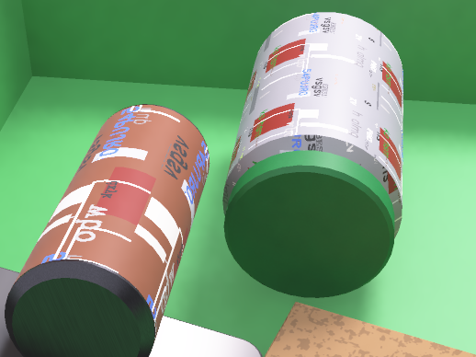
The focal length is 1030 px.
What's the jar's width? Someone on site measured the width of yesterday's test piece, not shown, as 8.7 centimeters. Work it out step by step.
Distance ≈ 46.5 cm
Edges: (232, 153), (401, 155)
Apparent span = √((401 − 232)² + (155 − 153)²) = 169 px
Physical span = distance × apparent span / focal length = 46.5 × 169 / 1030 = 7.6 cm
